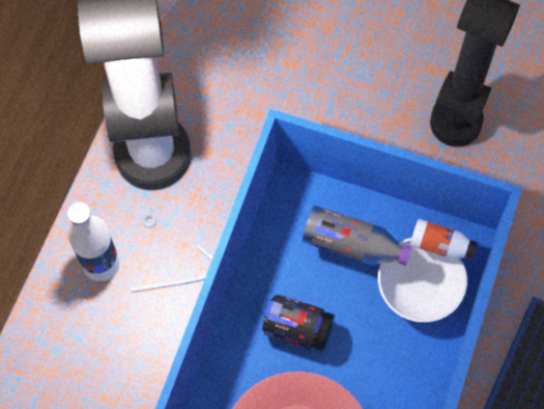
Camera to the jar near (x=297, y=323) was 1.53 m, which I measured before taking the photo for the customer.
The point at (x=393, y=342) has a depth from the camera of 1.57 m.
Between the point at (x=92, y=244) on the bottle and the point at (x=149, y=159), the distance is 0.16 m.
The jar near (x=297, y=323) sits 1.53 m from the camera.
